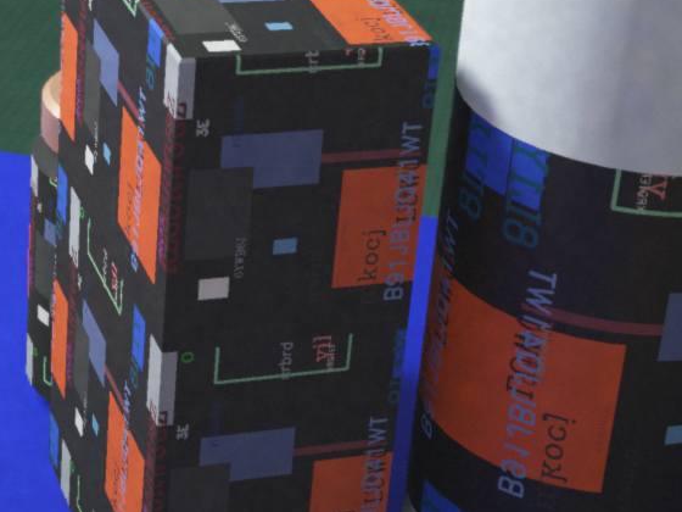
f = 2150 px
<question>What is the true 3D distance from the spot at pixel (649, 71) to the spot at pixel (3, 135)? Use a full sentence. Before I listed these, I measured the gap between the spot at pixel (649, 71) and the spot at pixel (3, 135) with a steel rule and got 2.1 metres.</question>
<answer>The straight-line distance between the spot at pixel (649, 71) and the spot at pixel (3, 135) is 2.1 metres.</answer>
